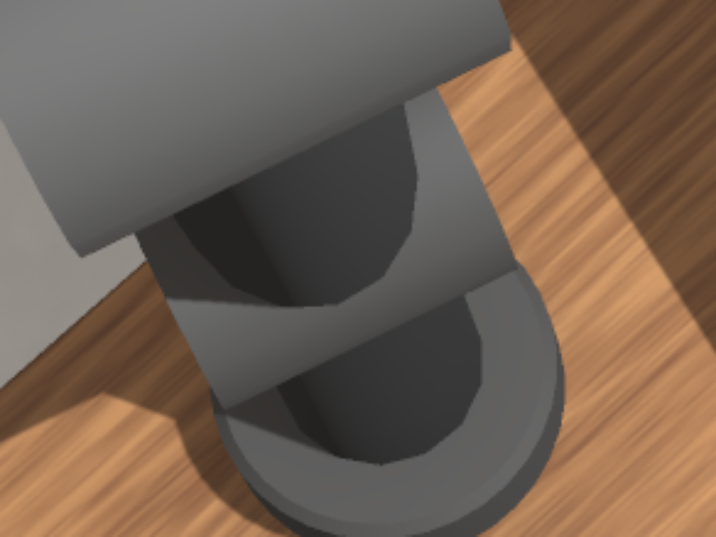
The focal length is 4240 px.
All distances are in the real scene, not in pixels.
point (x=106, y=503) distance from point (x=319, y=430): 103 mm
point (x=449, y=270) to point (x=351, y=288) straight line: 39 mm
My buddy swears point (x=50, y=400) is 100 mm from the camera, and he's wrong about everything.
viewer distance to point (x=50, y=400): 1433 mm
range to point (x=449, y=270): 1213 mm
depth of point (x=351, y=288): 1186 mm
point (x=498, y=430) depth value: 1370 mm
